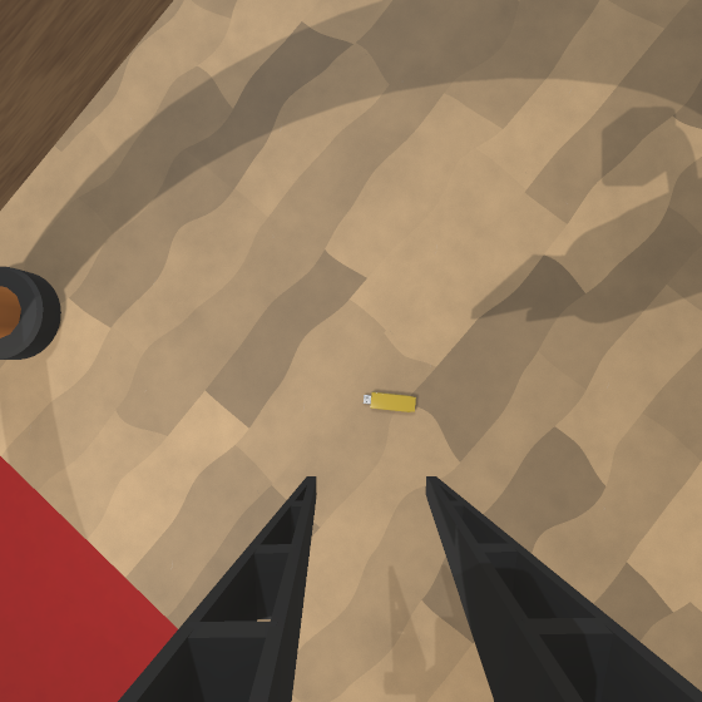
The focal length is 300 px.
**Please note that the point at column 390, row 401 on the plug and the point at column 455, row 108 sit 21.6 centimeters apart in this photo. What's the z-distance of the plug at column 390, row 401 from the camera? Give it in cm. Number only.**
21

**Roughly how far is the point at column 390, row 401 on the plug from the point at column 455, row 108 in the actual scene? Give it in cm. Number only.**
21.6

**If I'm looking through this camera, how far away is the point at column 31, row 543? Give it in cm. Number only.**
76.3

